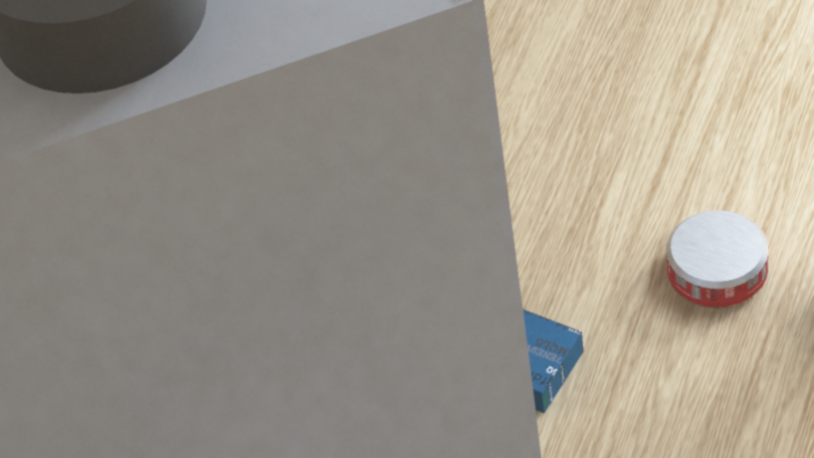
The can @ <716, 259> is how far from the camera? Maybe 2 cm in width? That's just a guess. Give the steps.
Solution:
Actual size ≈ 8.3 cm
Edge pixels: (667, 258), (767, 258)
Apparent size = 767 - 667 = 100 px
Focal length ≈ 2060 px
Distance = focal length * actual size / apparent size = 2060 * 8.3 / 100 = 171.0 cm
